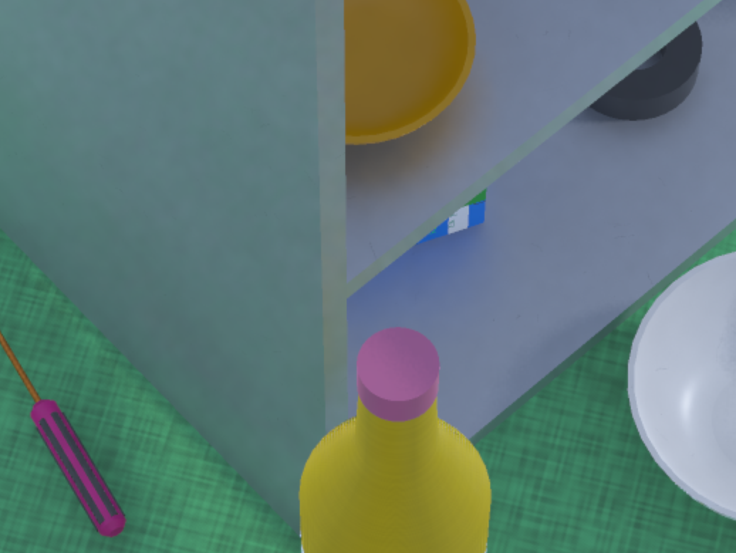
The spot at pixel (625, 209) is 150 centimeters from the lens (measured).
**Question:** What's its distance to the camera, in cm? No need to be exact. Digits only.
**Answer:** 150

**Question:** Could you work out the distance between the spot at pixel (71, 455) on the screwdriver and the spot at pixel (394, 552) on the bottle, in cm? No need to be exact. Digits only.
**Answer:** 28

